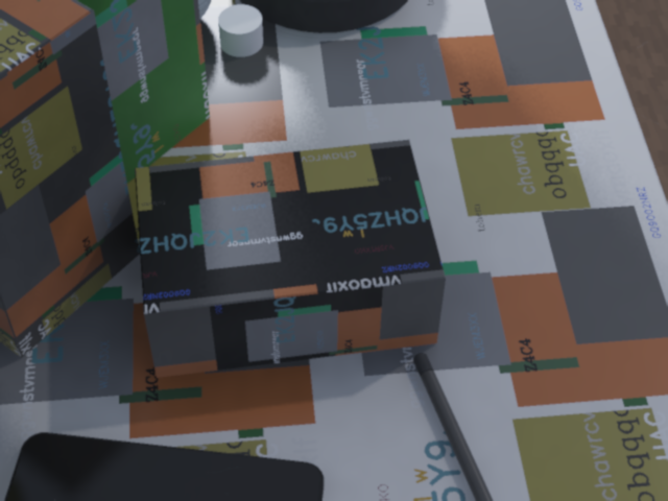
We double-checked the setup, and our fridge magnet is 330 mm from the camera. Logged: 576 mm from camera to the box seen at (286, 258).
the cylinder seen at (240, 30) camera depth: 734 mm
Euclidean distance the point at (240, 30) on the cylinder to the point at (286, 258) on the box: 213 mm
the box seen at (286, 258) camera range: 576 mm
